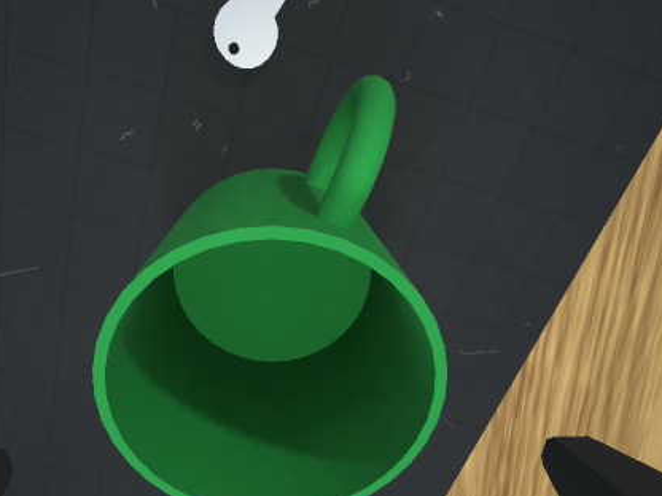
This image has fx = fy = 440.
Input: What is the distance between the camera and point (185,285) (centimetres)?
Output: 18.5
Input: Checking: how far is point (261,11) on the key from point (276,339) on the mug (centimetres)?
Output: 12.9
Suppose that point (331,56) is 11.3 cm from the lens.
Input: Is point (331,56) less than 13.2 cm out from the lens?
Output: Yes
